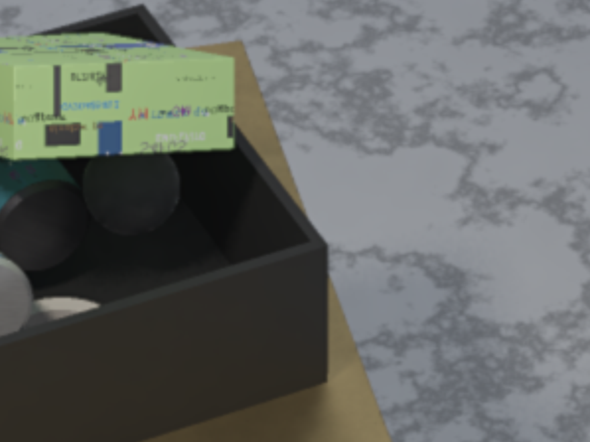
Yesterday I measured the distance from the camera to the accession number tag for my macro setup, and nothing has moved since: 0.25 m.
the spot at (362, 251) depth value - 3.83 m
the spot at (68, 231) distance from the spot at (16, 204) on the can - 0.05 m
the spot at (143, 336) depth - 2.62 m
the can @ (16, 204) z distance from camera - 2.73 m
